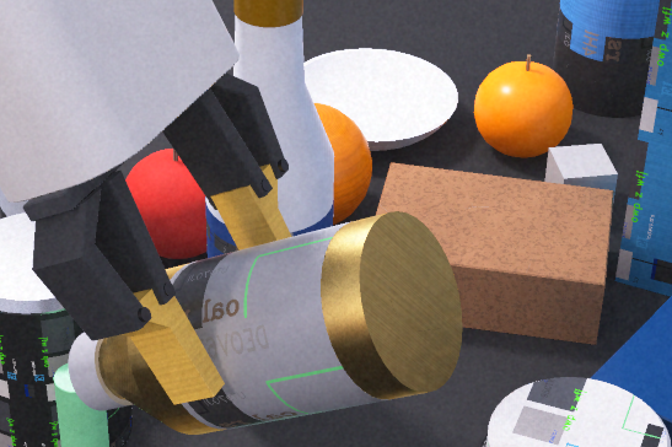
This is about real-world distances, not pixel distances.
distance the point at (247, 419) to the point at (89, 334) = 7 cm
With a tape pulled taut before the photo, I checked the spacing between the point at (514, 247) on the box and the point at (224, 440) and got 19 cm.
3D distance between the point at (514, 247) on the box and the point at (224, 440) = 19 cm
